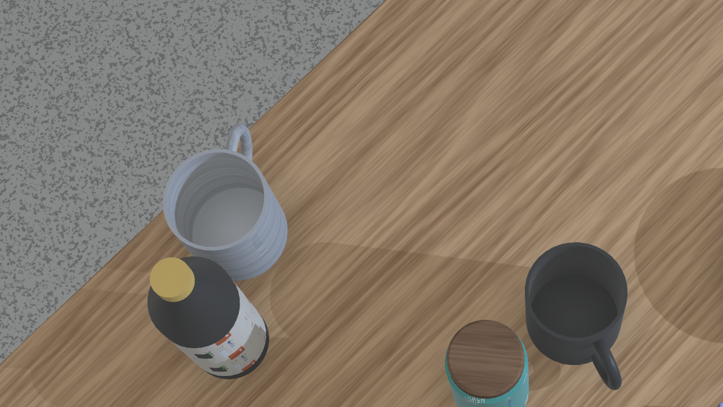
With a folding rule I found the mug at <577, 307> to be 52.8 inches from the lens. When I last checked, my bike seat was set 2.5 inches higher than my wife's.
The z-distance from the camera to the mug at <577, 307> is 52.8 inches.
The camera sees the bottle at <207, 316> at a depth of 47 inches.
